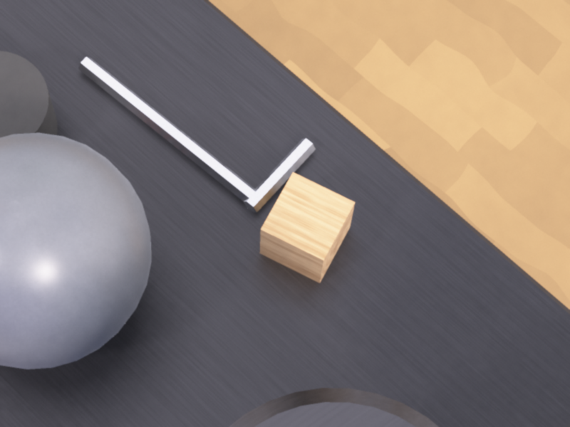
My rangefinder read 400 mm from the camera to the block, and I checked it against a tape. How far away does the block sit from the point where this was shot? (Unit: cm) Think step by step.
Depth = 40.0 cm (your figure)
There's nothing to calculate: the depth is 40.0 cm.
